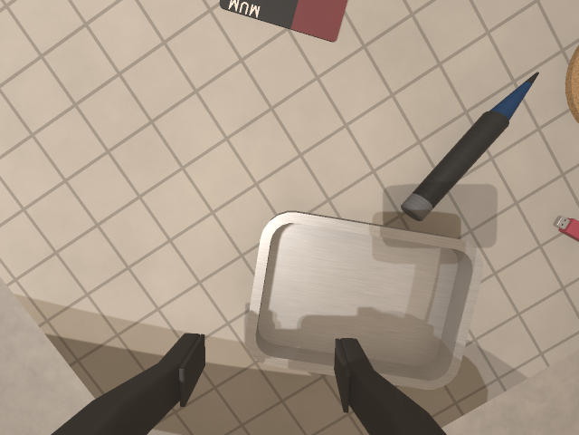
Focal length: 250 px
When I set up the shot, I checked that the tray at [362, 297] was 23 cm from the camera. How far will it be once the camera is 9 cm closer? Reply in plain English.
Going by the figure you gave, it's 14 cm.

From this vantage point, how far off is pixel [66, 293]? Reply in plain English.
The depth is 23.2 cm.

